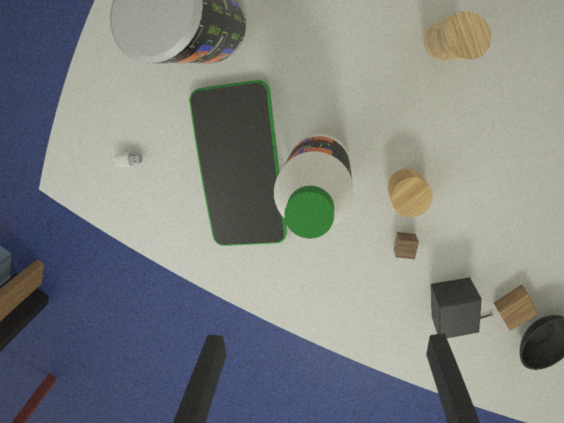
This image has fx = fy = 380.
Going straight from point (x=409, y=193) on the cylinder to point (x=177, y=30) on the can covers 8.9 in.
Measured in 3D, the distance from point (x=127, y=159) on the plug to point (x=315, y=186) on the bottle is 8.7 in.
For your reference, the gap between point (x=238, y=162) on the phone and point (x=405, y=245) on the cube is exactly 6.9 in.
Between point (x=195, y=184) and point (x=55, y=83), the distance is 39 in.
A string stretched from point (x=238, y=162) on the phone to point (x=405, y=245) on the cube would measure 6.9 in.
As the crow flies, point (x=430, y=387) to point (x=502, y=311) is 5.9 in.
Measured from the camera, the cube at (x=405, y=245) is 13.6 in away.
